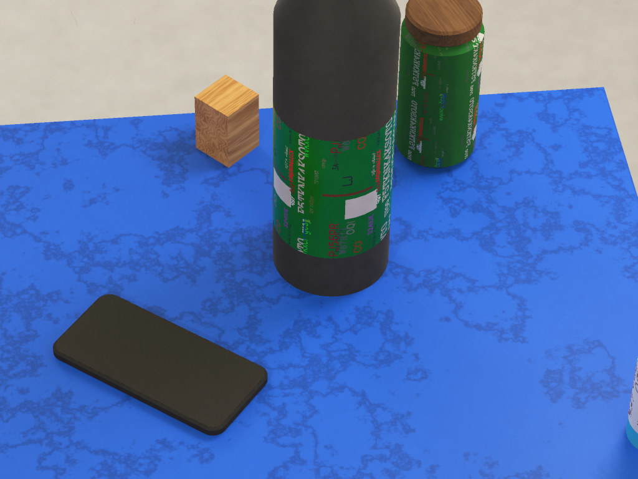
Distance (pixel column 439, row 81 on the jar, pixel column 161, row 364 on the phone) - 0.31 meters.
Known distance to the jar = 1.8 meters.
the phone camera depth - 1.7 meters.
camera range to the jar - 1.8 meters.
